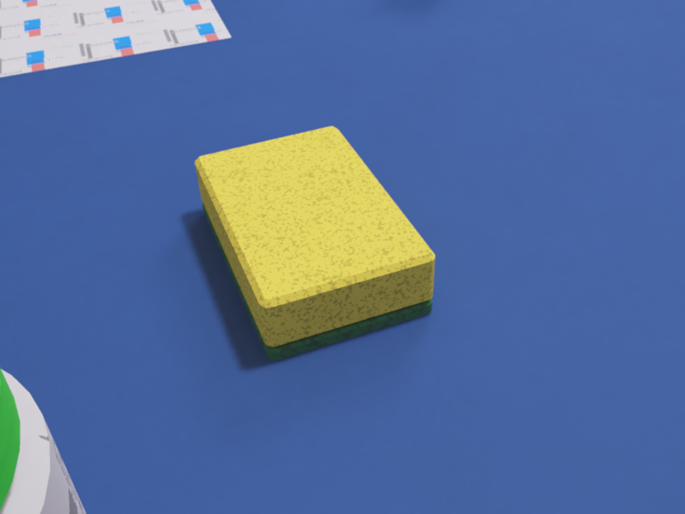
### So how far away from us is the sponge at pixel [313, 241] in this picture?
27.4 centimeters

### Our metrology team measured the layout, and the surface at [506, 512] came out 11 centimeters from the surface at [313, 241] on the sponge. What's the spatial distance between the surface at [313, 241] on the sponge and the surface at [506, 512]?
11 centimeters

